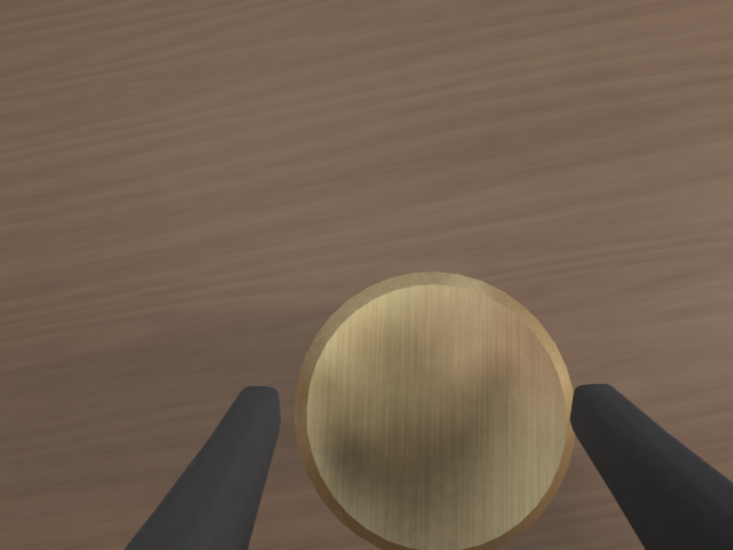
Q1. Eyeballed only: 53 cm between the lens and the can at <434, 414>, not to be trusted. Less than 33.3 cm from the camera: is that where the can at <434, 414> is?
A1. Yes

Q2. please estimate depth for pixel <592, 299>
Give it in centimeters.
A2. 22.9

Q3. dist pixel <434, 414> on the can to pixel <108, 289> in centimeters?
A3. 19.5

